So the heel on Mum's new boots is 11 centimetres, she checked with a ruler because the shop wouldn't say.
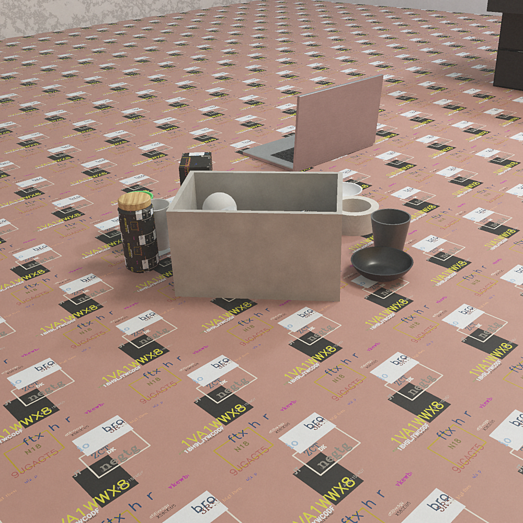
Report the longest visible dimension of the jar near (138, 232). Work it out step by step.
Distance from the camera ~ 127.0 cm
Edge pixels: (133, 192), (144, 272)
Size in pixels = sqrt((144 - 133)**2 + (272 - 192)**2) = 81 px
Focal length ~ 660 px
Real size = distance from the camera * size in pixels / focal length = 127.0 * 81 / 660 = 15.6 cm
